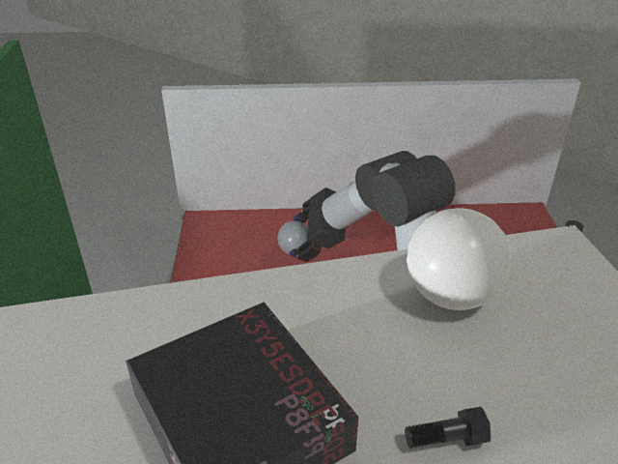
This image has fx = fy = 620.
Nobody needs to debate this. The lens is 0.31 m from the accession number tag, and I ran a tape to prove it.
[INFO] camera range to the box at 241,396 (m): 0.273
